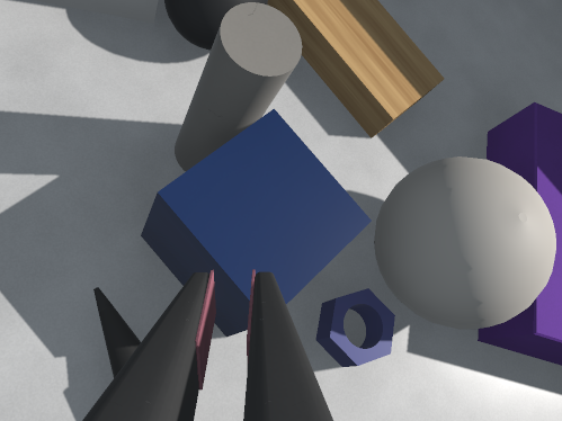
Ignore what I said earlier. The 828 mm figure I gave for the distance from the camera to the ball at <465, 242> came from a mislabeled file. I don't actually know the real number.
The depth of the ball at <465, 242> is 175 mm.
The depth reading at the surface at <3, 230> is 183 mm.
